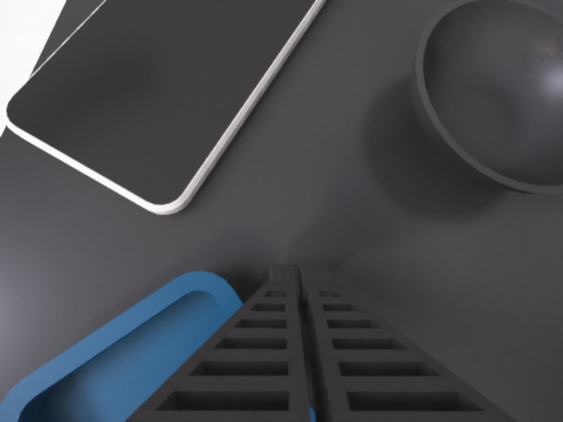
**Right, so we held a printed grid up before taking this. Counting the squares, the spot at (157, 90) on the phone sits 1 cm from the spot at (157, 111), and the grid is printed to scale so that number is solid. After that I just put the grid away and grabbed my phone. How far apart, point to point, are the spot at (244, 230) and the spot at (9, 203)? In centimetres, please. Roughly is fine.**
roughly 9 cm

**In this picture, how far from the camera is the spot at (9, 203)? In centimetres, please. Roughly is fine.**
roughly 12 cm

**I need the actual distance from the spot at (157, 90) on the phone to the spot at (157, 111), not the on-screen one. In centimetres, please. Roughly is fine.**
1 cm

